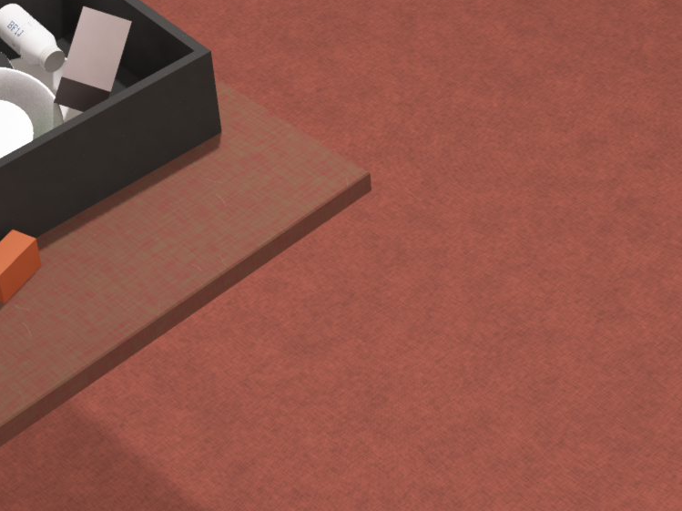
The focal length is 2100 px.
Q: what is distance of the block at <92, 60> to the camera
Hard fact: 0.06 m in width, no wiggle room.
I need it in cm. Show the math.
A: True size ≈ 6.0 cm (from the question)
Edge pixels: (68, 54), (117, 69)
Size in pixels = sqrt((117 - 68)^2 + (69 - 54)^2) = 51 px
Depth = focal length * true size / size in pixels = 2100 * 6.0 / 51 = 247.1 cm
